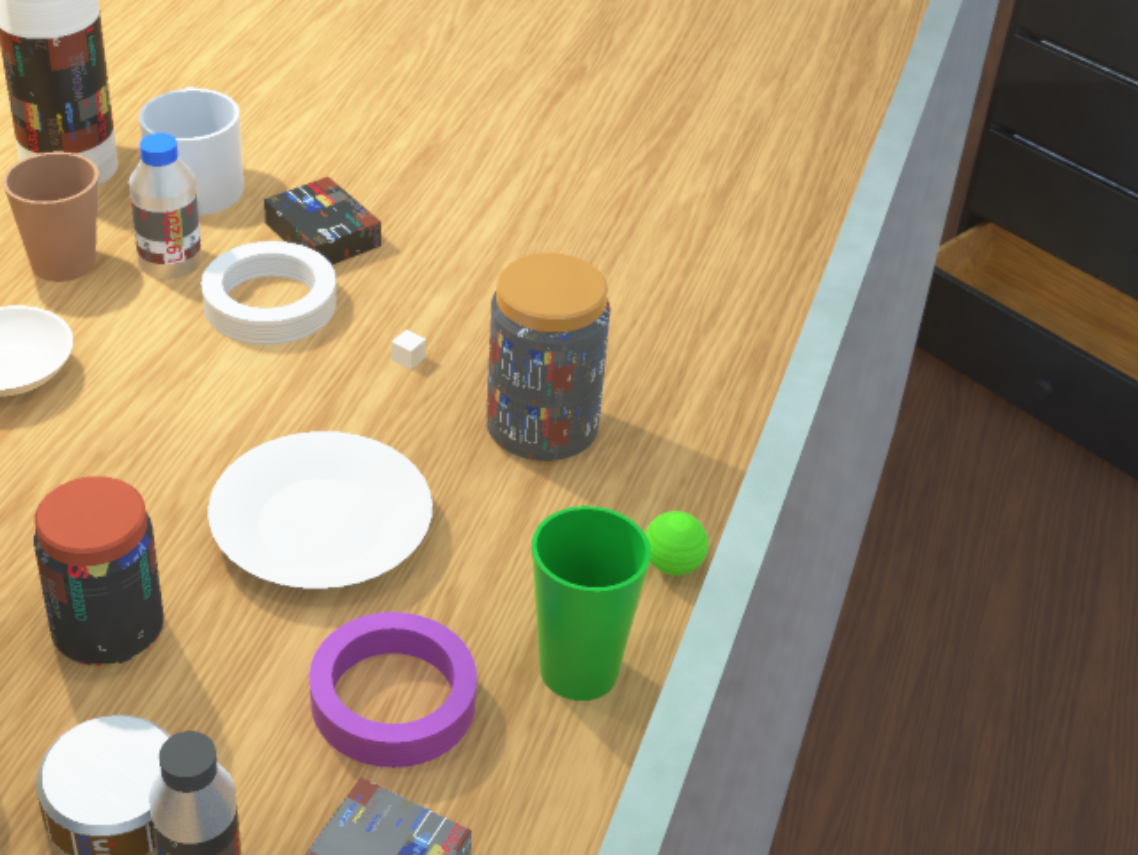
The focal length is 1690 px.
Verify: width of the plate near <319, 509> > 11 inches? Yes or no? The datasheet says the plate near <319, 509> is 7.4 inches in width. No.
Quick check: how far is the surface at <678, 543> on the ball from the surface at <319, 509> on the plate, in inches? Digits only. 12.1
